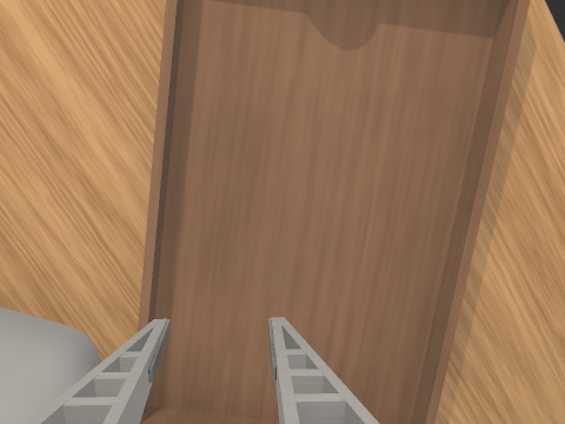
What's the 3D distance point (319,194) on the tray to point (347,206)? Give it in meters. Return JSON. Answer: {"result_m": 0.016}
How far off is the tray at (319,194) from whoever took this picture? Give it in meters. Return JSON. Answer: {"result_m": 0.245}
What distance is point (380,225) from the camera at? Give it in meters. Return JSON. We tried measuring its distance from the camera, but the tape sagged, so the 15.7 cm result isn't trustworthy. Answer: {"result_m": 0.249}
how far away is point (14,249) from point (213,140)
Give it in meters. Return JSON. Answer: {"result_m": 0.124}
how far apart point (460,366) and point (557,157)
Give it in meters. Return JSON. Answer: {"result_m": 0.124}
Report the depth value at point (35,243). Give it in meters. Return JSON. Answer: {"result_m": 0.246}
